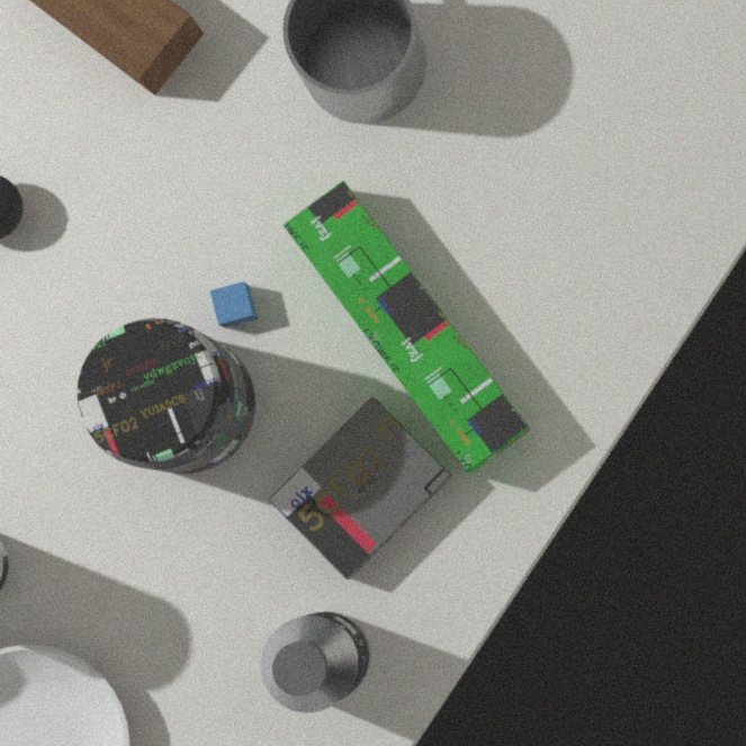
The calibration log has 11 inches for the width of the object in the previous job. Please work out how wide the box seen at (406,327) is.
1.8 inches.
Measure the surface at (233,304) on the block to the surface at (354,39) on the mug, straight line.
7.4 inches.
